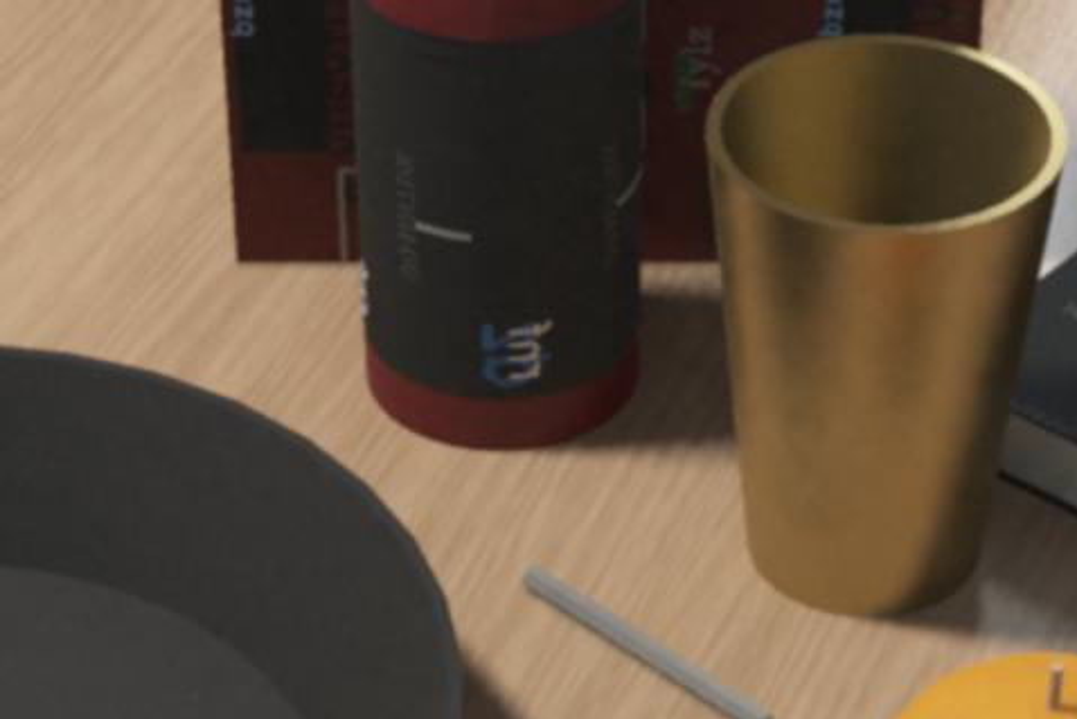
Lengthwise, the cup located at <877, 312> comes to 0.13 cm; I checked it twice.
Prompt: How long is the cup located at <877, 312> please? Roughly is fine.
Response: It looks closer to 0.13 metres, so I'd double-check that 0.13 cm.

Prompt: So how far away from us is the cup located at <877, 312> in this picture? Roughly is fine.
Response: 0.83 metres

